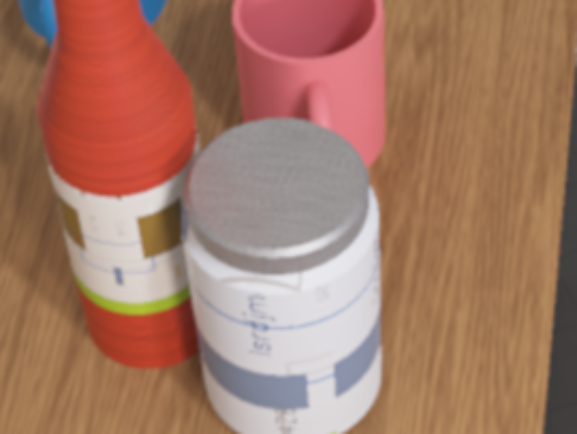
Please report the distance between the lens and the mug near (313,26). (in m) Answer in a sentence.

The camera is 0.844 m from the mug near (313,26).

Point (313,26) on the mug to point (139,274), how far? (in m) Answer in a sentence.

The distance is about 0.184 m.

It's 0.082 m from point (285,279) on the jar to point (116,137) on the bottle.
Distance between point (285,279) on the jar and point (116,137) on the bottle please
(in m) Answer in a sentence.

No need to estimate: it's 0.082 m.

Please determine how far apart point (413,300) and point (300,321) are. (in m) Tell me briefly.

Straight line: 0.128 m.

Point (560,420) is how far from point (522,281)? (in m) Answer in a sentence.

I get 0.311 m.

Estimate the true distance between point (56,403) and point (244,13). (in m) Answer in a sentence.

It comes to 0.195 m.

